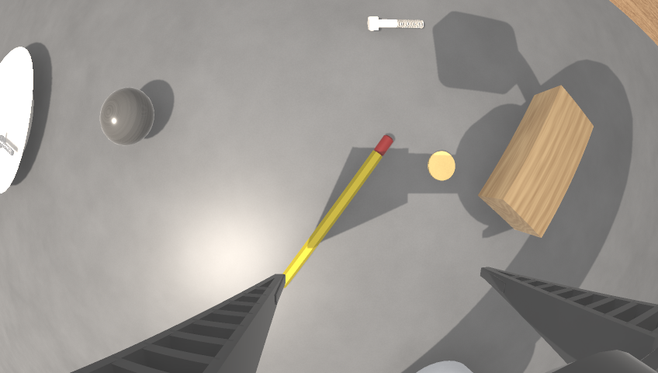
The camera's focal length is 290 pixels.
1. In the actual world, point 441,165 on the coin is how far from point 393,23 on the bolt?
0.097 m
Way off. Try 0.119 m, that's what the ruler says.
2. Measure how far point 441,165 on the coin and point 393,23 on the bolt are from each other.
0.119 m
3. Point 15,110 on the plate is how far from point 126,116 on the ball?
0.275 m
